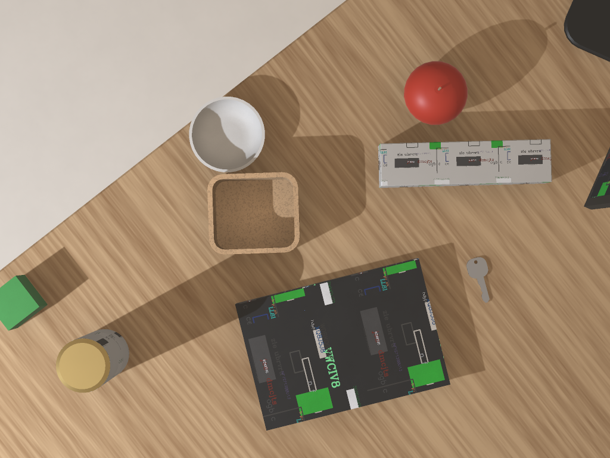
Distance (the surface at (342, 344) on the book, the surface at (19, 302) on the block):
34 cm.
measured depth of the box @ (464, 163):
126 cm.
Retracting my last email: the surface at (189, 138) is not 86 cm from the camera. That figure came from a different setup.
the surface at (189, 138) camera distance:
127 cm.
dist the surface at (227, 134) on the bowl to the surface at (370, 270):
21 cm.
